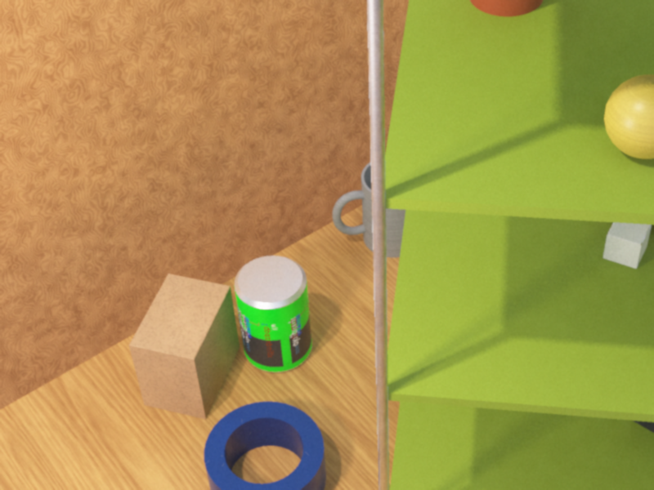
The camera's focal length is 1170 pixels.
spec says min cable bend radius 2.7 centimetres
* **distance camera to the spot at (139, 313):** 153.7 centimetres
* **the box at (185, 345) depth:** 114.6 centimetres
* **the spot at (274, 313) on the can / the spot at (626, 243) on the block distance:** 35.9 centimetres
